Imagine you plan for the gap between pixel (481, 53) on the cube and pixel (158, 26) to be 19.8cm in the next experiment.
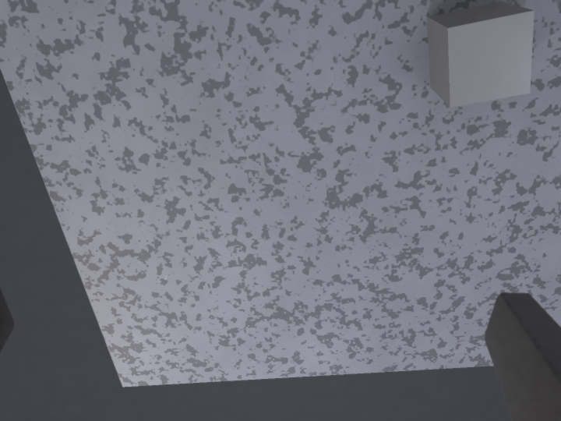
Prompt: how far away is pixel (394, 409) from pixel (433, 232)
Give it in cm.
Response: 125.4cm

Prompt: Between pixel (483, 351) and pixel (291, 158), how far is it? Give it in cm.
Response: 22.5cm

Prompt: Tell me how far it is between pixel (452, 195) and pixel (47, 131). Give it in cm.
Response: 25.9cm

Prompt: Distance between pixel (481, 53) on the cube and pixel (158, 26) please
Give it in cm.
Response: 16.9cm

